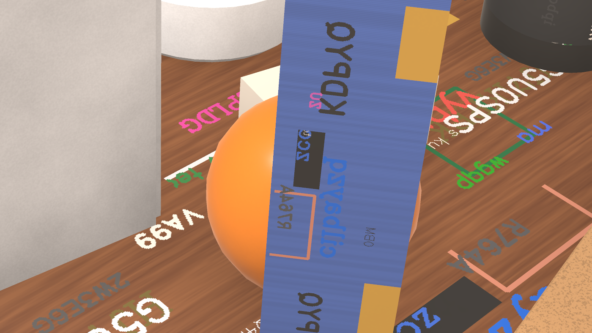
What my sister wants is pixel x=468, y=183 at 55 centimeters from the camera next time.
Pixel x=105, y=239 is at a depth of 45 centimeters.
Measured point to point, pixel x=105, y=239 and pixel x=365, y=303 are 14 centimeters apart.
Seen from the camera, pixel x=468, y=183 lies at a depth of 50 centimeters.
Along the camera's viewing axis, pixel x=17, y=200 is 42 centimeters out.
